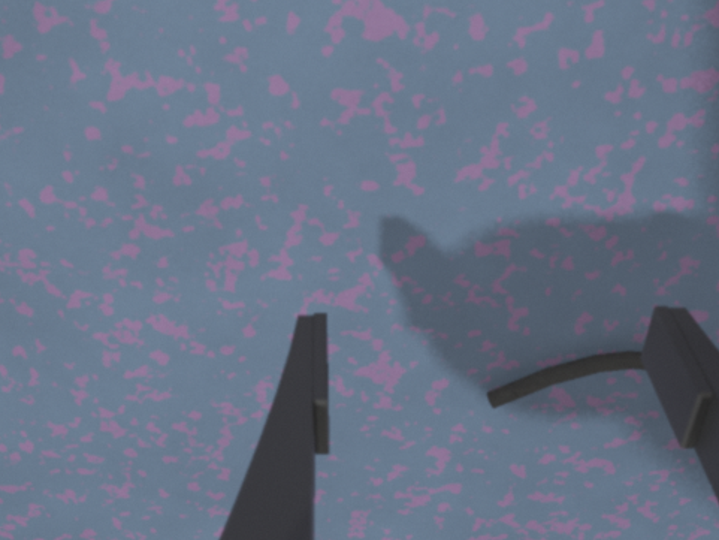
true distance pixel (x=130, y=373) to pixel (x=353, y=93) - 10.5 centimeters
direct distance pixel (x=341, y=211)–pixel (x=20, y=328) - 9.4 centimeters
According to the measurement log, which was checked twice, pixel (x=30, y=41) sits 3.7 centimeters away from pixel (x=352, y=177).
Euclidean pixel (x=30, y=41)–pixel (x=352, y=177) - 3.7 centimeters
